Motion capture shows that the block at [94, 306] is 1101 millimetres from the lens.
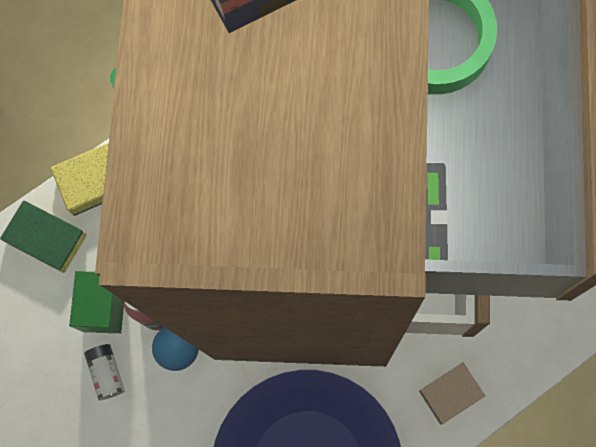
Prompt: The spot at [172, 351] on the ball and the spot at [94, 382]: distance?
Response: ~108 millimetres

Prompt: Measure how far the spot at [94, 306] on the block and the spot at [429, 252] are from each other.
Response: ~515 millimetres

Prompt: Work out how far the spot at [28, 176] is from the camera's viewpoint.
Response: ~1977 millimetres

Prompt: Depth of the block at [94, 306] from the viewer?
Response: 1101 millimetres

